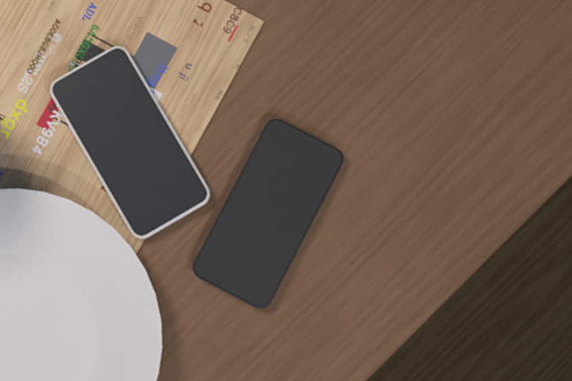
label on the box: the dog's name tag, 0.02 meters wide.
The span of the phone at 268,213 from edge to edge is 0.07 meters.
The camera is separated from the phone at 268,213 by 1.55 meters.
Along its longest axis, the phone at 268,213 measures 0.15 meters.
